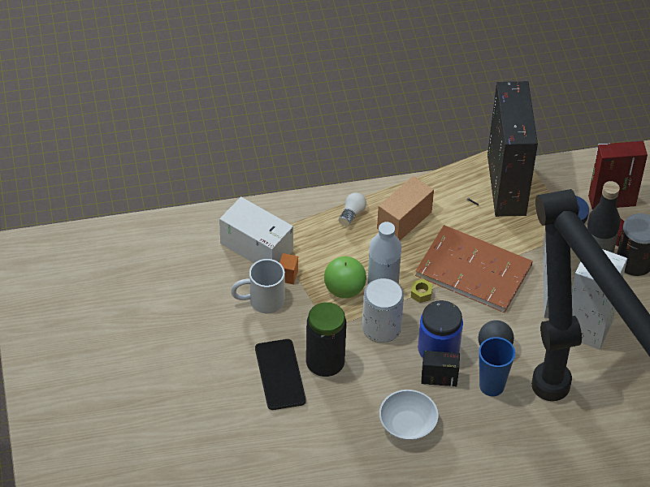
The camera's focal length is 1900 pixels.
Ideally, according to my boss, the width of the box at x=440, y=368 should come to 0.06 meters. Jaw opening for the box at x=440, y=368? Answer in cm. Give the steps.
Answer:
Distance from the camera ≈ 347.7 cm
Endpoints: (422, 367), (458, 370)
Apparent span = √((458 - 422)² + (370 - 367)²) = 36 px
Physical span = distance from the camera · apparent span / focal length = 347.7 · 36 / 1900 = 6.6 cm
